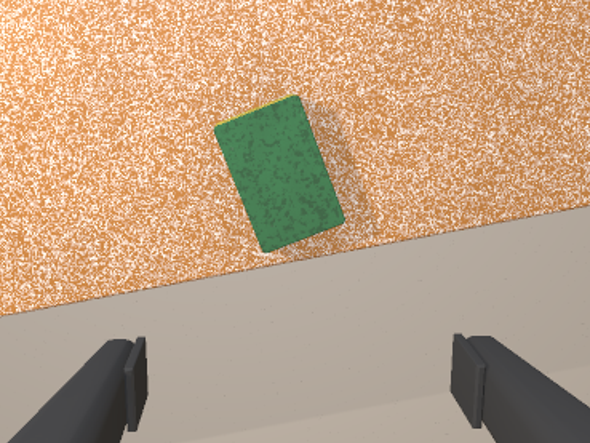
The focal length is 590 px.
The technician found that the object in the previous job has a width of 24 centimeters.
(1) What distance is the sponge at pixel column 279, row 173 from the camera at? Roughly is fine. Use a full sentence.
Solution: Seen from the camera, the sponge at pixel column 279, row 173 lies at a depth of 38 centimeters.
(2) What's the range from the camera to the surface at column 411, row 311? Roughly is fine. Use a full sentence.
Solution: The range from the camera to the surface at column 411, row 311 is 122 centimeters.
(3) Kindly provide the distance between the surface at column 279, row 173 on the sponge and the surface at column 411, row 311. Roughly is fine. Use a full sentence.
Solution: The straight-line distance between the surface at column 279, row 173 on the sponge and the surface at column 411, row 311 is 90 centimeters.
